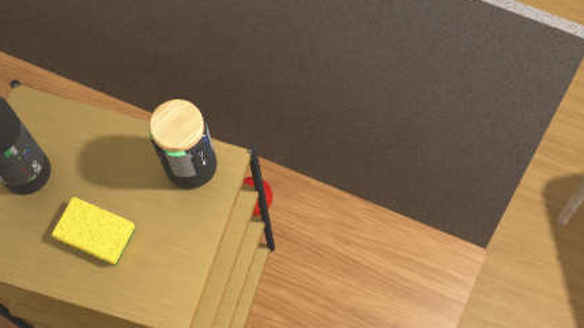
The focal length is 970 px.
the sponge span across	0.07 m
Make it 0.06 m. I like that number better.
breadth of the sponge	0.07 m
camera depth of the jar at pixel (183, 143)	1.29 m
